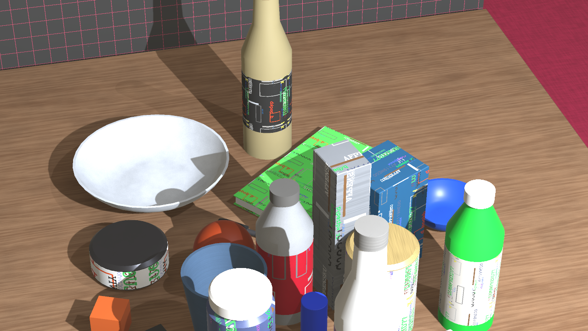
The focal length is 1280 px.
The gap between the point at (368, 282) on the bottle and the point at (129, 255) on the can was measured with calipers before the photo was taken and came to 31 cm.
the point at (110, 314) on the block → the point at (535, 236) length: 44 cm.
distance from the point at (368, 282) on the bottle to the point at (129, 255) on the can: 31 cm.
